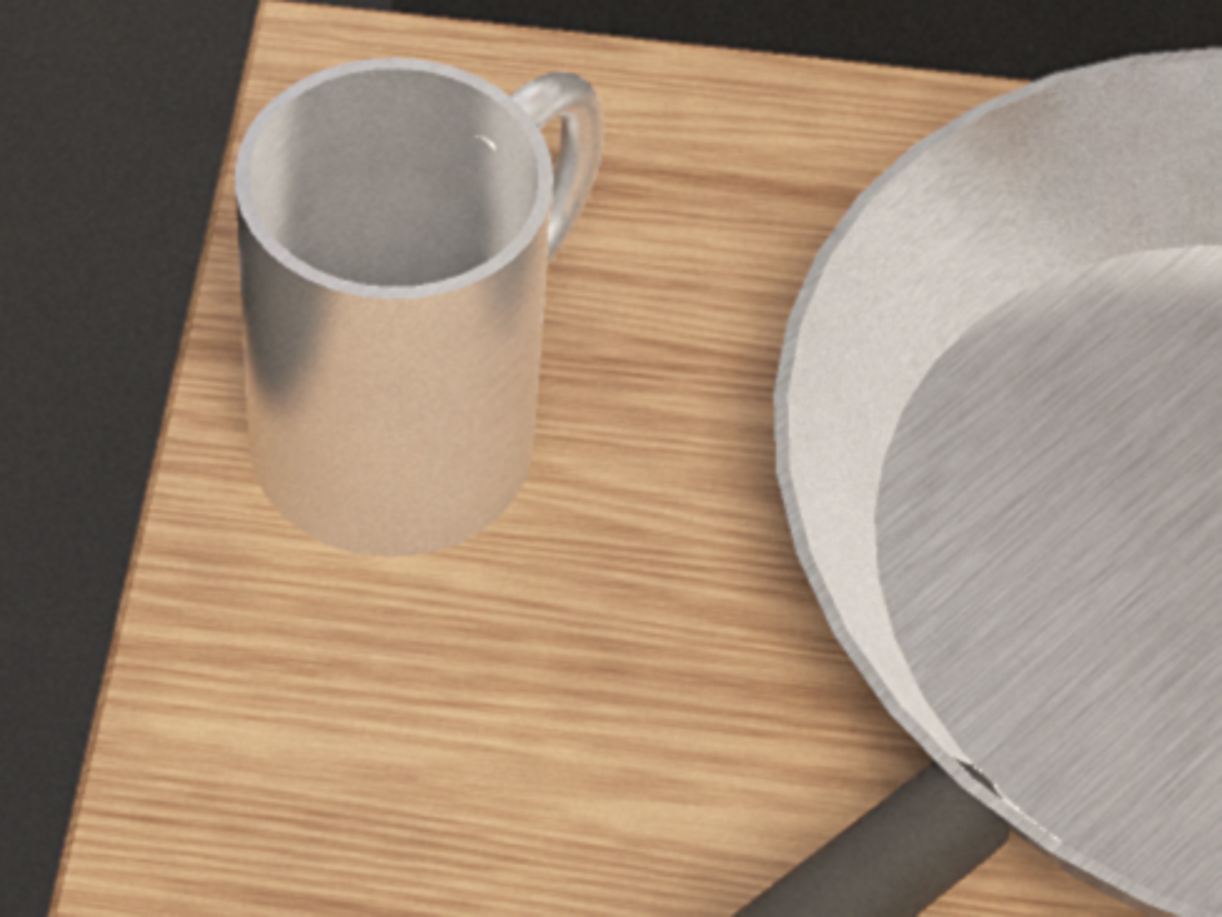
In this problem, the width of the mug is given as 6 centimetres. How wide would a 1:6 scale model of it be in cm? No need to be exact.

1 centimetre

